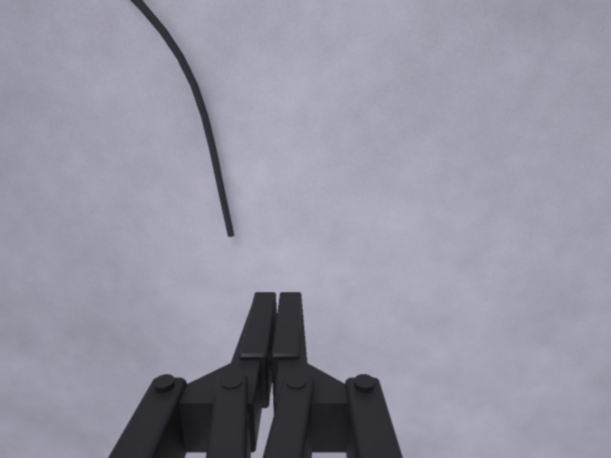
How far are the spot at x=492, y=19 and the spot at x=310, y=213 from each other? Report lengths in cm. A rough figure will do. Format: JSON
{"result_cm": 11}
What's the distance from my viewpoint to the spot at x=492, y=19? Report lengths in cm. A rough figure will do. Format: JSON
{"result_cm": 16}
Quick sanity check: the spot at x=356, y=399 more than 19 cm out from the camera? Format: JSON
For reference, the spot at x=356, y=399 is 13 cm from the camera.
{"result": false}
